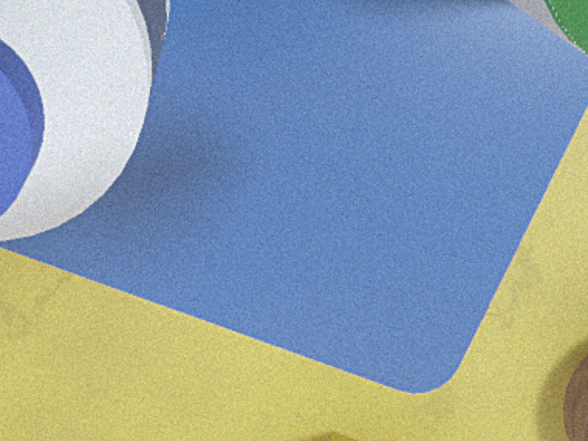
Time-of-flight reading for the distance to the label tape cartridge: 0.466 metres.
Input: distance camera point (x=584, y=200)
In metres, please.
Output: Approximately 0.31 metres
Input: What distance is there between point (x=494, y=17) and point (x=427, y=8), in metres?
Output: Approximately 0.016 metres
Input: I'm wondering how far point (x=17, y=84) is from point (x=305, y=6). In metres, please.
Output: Approximately 0.132 metres
